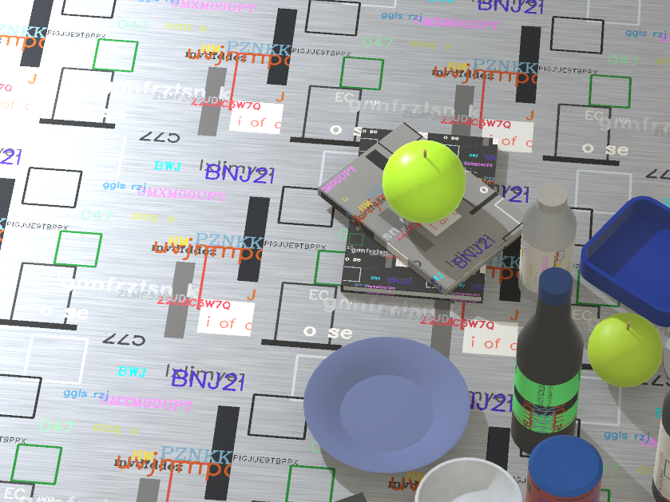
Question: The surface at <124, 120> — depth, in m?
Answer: 3.06

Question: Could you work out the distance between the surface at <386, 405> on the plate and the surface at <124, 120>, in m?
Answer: 0.44

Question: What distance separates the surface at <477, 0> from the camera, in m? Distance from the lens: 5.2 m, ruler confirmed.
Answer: 5.2

